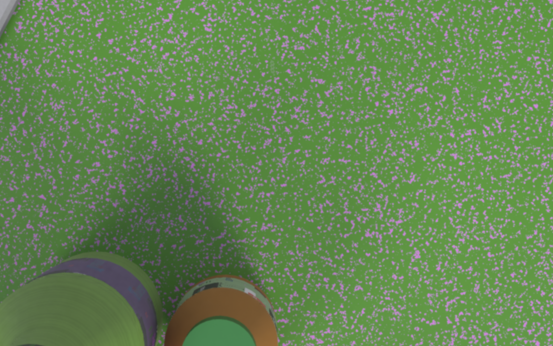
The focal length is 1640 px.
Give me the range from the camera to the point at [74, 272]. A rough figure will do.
Relative to the camera, the point at [74, 272] sits at a depth of 0.63m.
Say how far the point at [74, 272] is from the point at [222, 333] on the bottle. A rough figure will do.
A string stretched from the point at [222, 333] on the bottle to the point at [74, 272] would measure 0.06m.
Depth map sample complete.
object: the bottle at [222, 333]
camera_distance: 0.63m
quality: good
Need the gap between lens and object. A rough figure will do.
In camera coordinates, the bottle at [222, 333] has a depth of 0.63m.
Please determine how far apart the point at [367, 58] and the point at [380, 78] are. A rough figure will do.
Taking depth into account, the point at [367, 58] and the point at [380, 78] are 0.01m apart.
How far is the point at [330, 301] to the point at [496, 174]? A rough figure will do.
In the real scene, the point at [330, 301] and the point at [496, 174] are separated by 0.09m, point to point.
